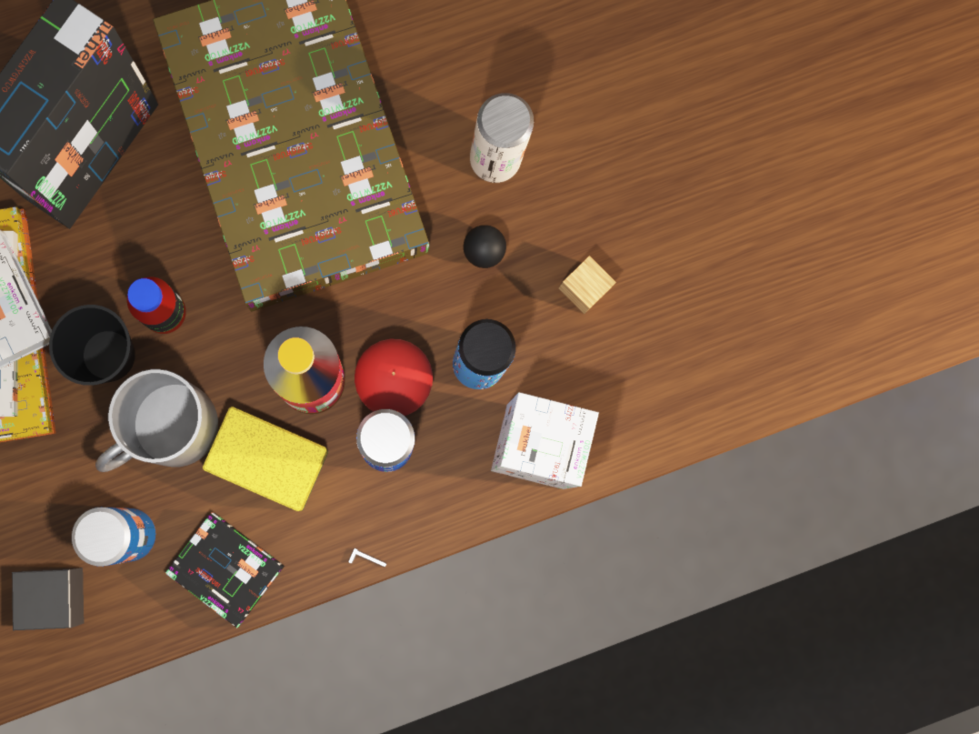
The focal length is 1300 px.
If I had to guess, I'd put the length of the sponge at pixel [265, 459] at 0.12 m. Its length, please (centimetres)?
10.6

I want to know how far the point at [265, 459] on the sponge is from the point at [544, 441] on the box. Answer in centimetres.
27.9

